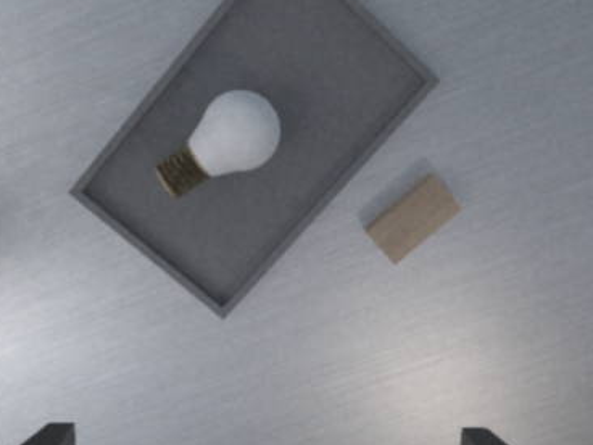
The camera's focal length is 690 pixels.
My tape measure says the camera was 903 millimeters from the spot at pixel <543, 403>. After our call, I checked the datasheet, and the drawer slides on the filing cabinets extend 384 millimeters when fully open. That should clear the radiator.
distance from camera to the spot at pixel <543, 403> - 903 millimeters
